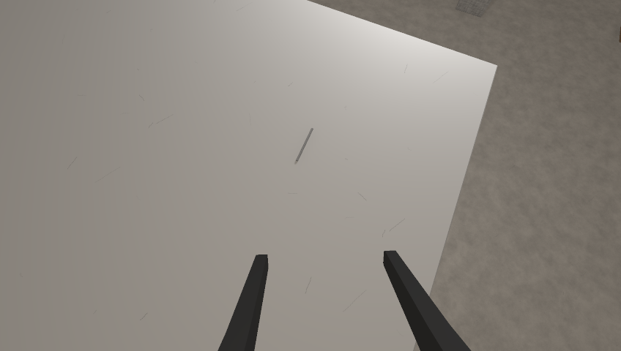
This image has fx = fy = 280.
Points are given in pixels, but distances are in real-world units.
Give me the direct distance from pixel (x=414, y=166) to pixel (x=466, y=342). approx. 1109 mm
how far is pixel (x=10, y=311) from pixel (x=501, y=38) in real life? approx. 2333 mm
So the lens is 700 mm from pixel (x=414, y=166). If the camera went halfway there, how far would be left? 350 mm
